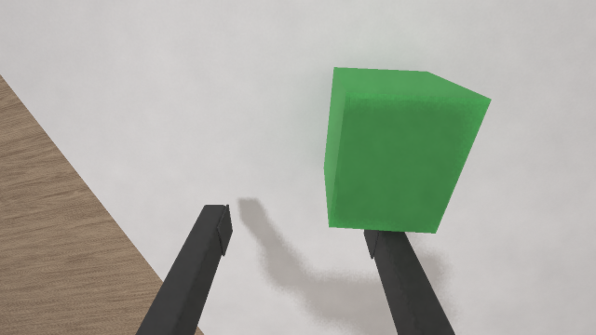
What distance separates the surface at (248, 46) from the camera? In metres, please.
0.113 meters

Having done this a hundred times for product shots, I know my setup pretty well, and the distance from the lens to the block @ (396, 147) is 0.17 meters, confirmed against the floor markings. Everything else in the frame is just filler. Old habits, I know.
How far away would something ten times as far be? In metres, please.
1.7 meters

